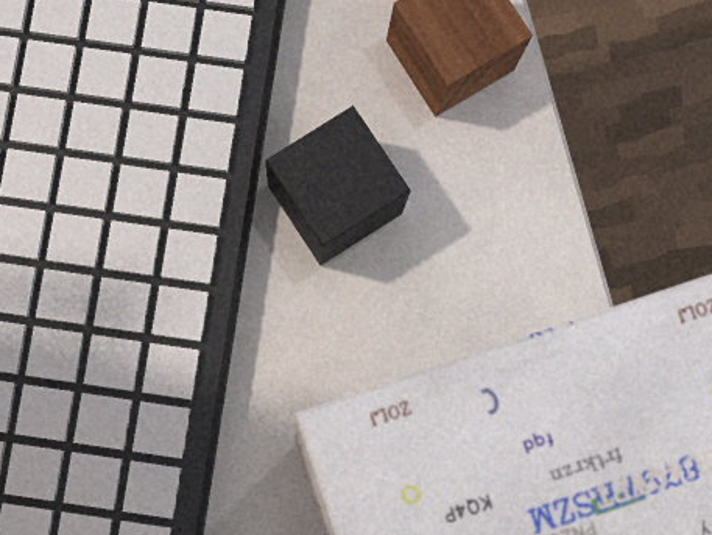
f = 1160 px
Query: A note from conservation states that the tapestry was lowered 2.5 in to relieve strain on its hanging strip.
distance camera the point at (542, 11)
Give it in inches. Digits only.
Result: 47.1
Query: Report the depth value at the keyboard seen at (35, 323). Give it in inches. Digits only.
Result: 14.6
